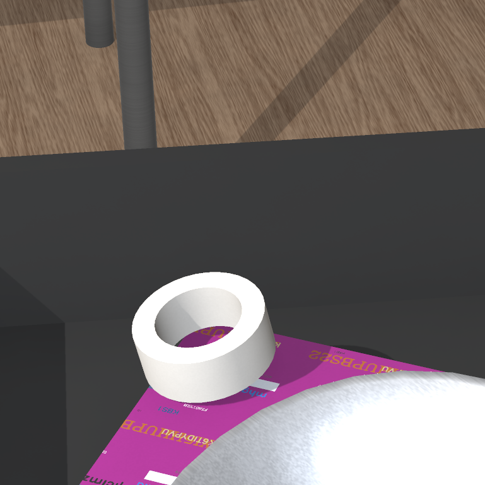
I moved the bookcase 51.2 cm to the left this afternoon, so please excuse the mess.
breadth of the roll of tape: 4.7 cm
